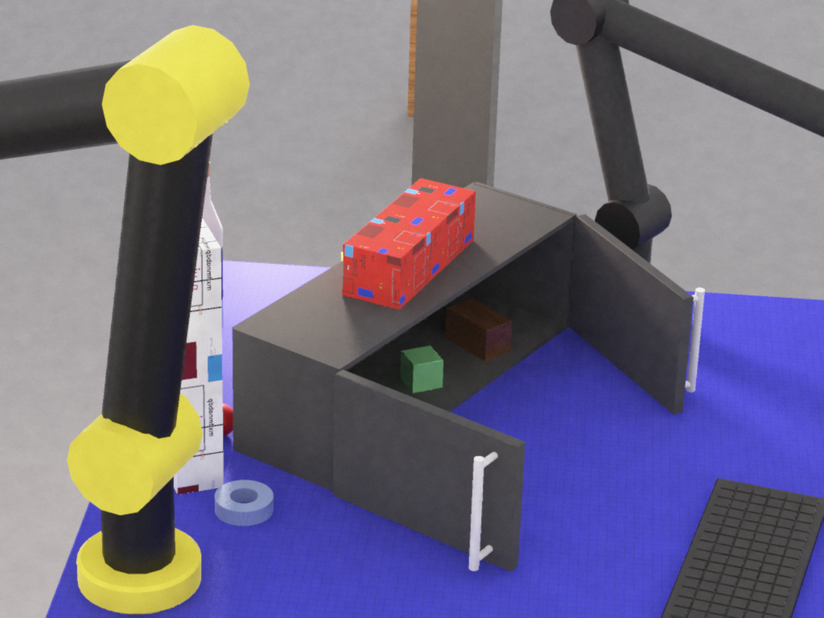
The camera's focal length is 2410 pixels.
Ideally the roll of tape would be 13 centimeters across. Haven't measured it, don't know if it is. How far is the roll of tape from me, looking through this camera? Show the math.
Actual size: about 6.5 cm
Opposite edges: (215, 502), (273, 502)
Size in pixels = 273 - 215 = 58 px
Distance = focal length * actual size / size in pixels = 2410 * 6.5 / 58 = 270.1 cm
